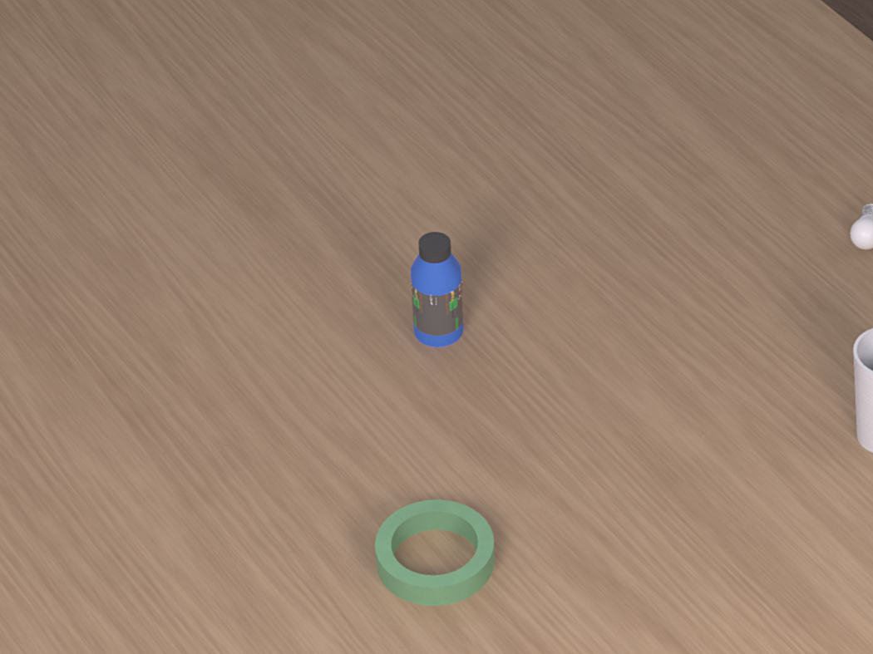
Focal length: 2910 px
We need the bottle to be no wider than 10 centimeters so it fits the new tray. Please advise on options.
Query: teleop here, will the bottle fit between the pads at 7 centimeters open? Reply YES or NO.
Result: YES
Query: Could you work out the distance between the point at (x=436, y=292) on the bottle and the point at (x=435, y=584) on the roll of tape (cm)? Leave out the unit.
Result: 33
